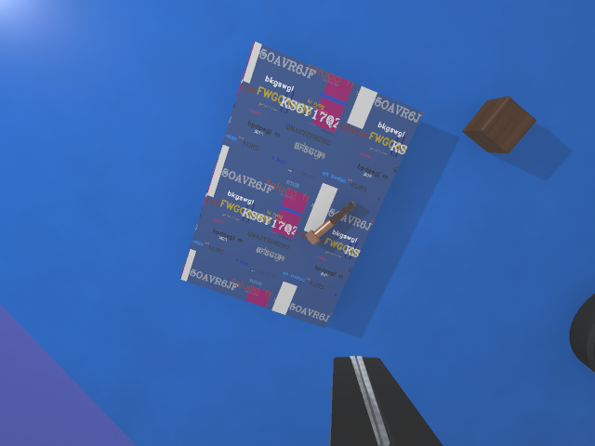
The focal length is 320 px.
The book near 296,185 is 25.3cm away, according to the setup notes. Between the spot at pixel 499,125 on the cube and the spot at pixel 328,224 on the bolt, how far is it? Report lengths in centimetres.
14.7cm.

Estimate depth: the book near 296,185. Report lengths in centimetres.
25.3cm.

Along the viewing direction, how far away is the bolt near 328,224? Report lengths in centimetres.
25.2cm.

